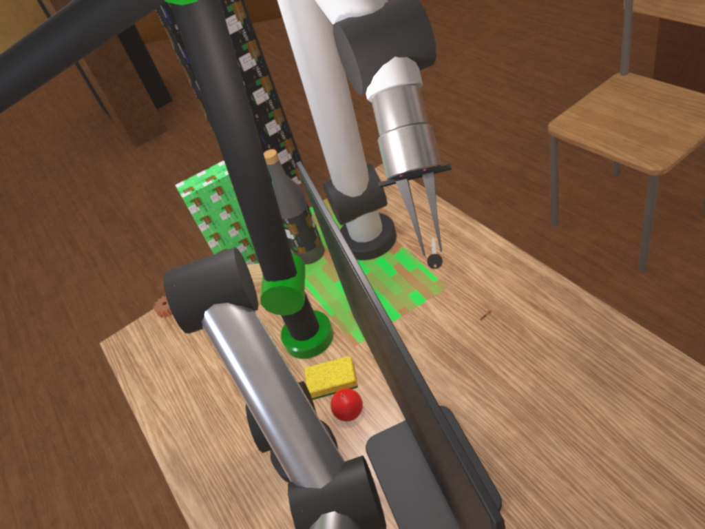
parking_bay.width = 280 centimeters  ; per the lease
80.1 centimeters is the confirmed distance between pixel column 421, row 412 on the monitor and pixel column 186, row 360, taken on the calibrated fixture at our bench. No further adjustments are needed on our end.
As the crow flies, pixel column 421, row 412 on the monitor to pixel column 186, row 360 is 80.1 centimeters.
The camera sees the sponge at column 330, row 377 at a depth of 120.7 centimeters.
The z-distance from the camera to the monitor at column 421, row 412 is 70.1 centimeters.
